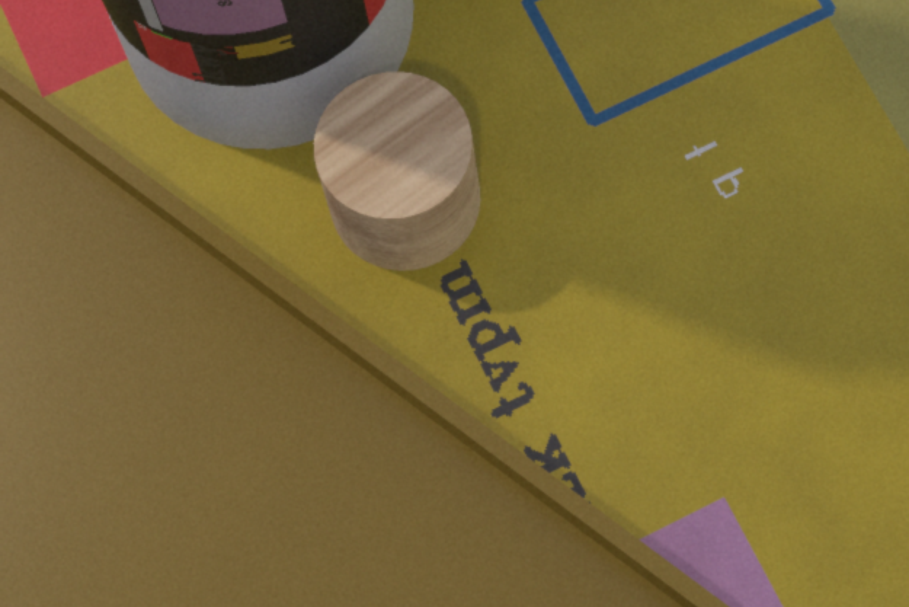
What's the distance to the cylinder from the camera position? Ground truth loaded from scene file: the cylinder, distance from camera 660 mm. 660 mm
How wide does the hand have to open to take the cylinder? 39 mm
